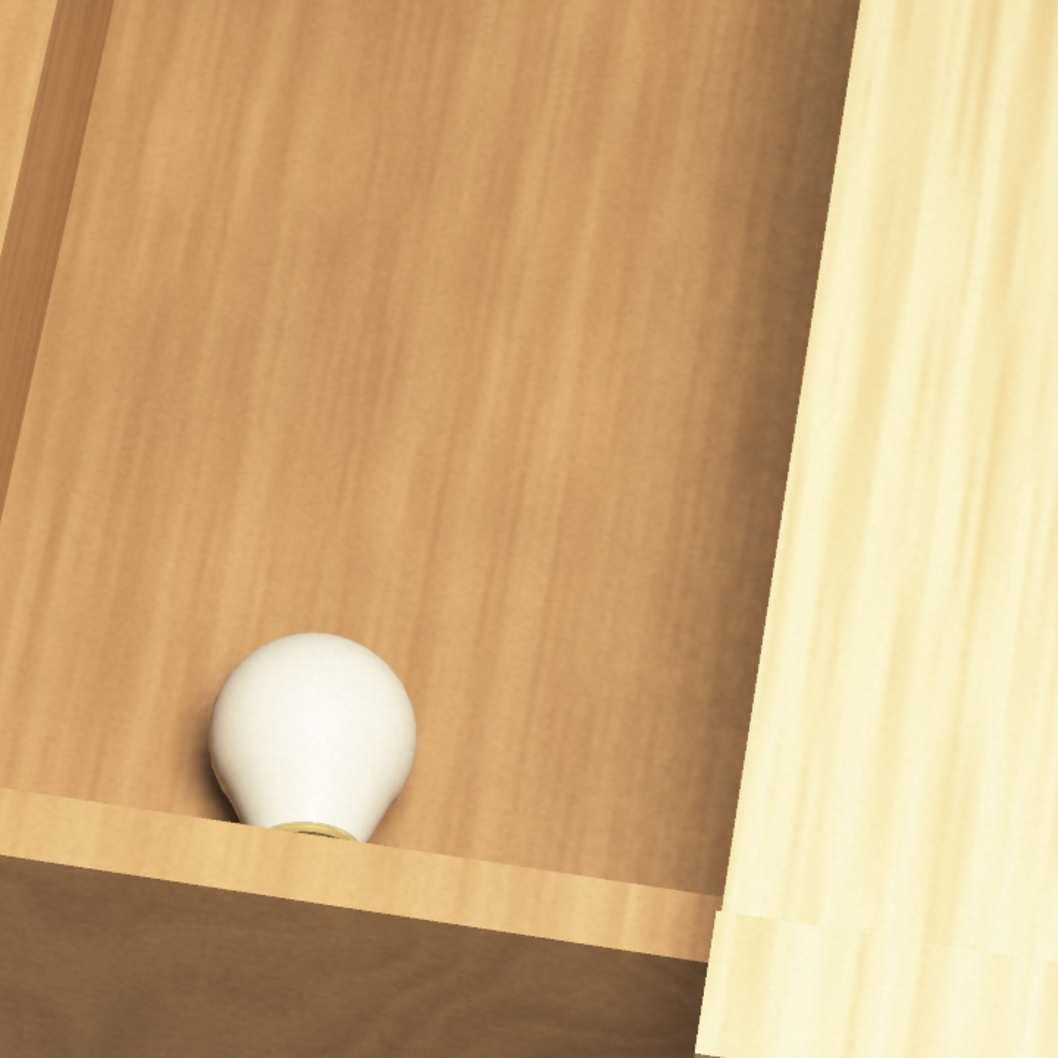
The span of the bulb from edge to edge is 2.3 cm.
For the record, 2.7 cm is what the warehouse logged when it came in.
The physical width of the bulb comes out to 2.7 cm.
